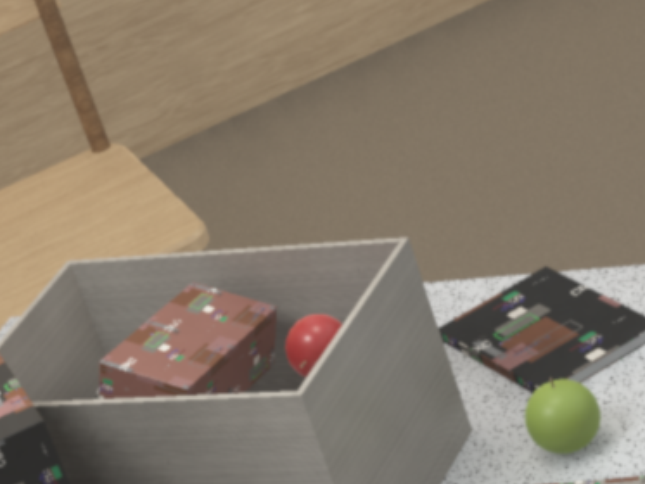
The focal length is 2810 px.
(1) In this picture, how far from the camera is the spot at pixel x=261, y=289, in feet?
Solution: about 8.9 feet
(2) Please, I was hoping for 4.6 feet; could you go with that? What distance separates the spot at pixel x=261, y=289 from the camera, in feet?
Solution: about 8.9 feet
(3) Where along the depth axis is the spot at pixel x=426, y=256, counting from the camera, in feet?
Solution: about 14.6 feet
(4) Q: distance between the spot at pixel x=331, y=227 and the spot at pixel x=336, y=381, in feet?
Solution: about 7.1 feet
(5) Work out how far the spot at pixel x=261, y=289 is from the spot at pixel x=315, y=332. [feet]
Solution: about 0.5 feet
